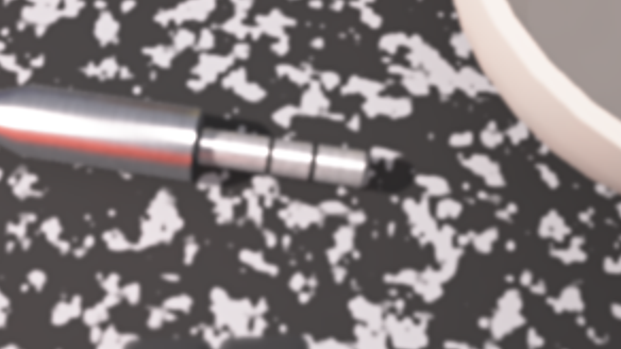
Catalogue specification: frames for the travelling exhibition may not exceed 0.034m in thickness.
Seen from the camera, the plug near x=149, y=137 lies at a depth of 0.14m.
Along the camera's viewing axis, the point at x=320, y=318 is 0.15m out.
